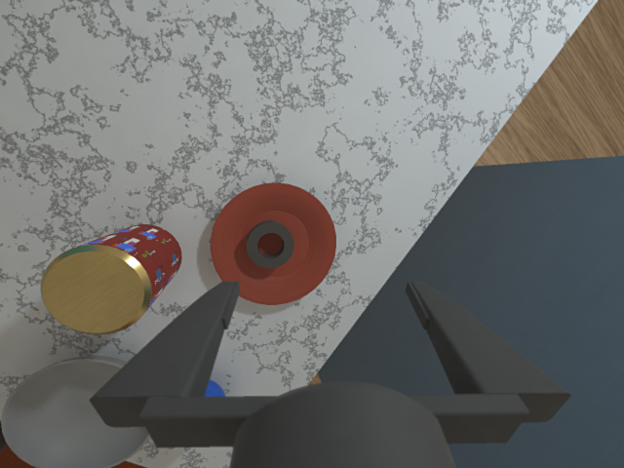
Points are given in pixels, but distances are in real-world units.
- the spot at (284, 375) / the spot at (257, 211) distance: 0.239m
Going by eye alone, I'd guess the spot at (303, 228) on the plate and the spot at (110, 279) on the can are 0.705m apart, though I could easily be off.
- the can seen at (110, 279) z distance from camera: 0.201m
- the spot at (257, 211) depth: 0.318m
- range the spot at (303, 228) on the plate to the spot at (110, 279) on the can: 0.203m
